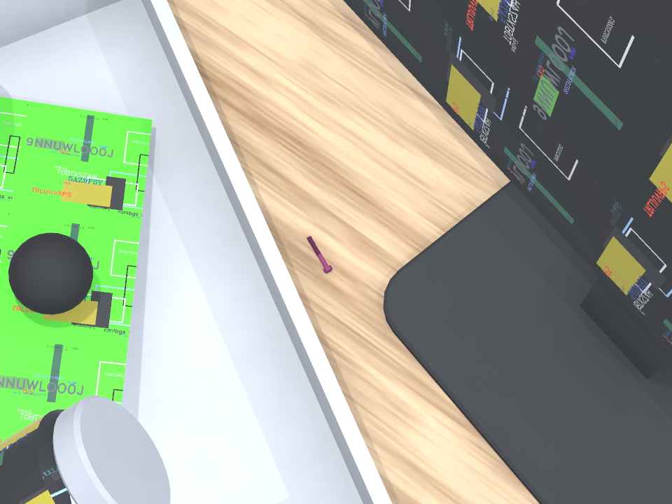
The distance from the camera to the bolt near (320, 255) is 68.3 cm.
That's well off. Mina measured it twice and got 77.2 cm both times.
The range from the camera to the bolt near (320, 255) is 77.2 cm.
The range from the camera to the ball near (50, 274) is 66.9 cm.
